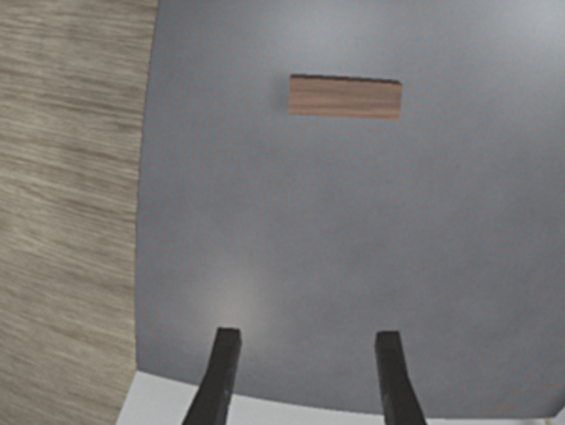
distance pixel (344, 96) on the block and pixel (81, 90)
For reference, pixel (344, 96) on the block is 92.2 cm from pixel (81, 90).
92.2 cm
